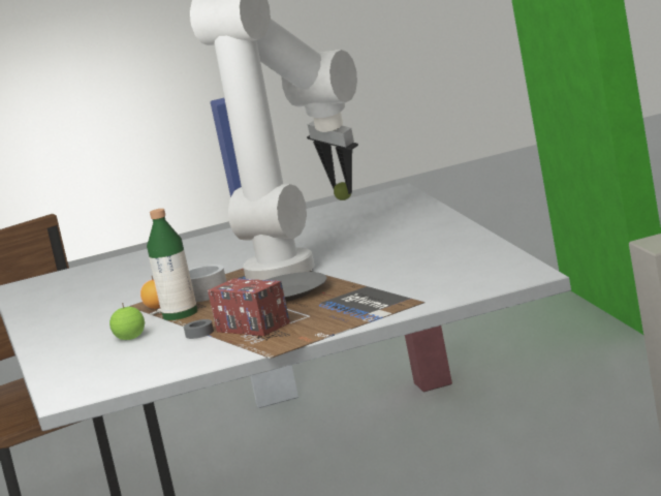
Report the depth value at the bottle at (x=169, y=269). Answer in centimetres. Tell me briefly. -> Close to 381 centimetres.
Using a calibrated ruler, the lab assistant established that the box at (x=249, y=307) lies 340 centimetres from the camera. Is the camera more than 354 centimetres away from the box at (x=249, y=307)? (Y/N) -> N
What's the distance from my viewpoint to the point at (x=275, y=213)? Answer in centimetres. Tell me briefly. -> Depth: 368 centimetres.
